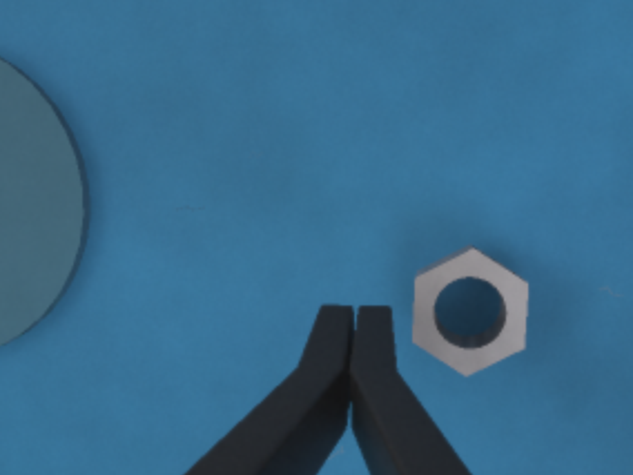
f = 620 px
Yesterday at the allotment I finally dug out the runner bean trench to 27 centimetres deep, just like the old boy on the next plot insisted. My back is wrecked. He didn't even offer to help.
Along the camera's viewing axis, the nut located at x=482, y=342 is 17.5 centimetres out.
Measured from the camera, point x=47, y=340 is 21.6 centimetres away.
